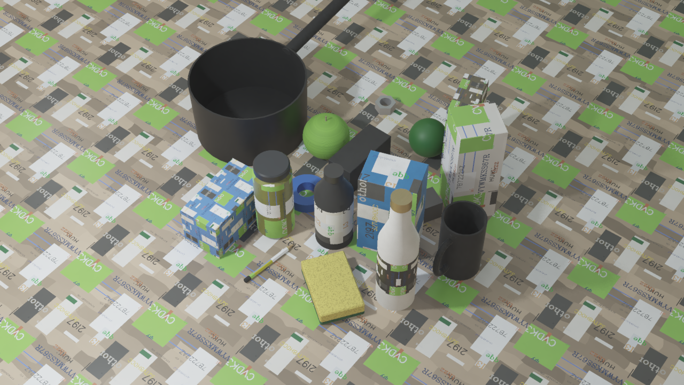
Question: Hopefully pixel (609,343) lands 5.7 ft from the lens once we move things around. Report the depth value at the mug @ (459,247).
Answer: Close to 5 ft.

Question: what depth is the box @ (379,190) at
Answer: 5 ft or so.

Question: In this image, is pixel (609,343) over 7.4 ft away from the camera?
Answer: Nope.

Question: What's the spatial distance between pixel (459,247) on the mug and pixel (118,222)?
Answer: Straight line: 1.8 ft.

